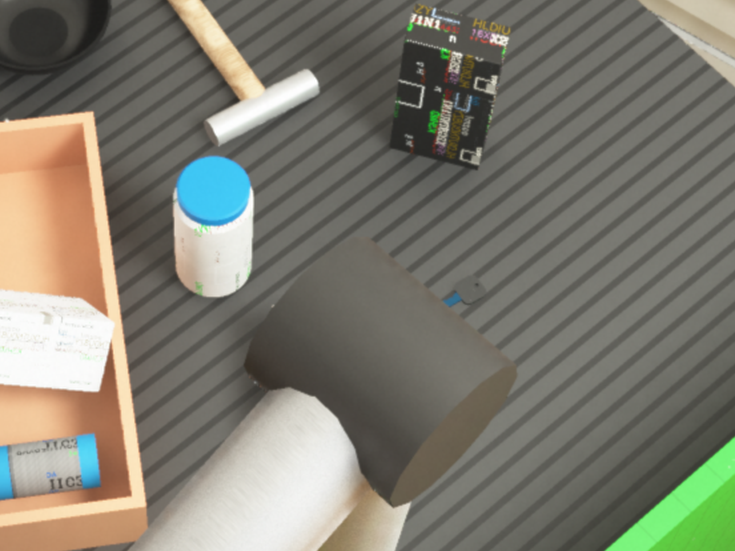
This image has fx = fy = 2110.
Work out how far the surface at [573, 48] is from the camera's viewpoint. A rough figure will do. About 203 centimeters
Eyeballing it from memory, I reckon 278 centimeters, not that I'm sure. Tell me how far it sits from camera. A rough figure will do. About 203 centimeters
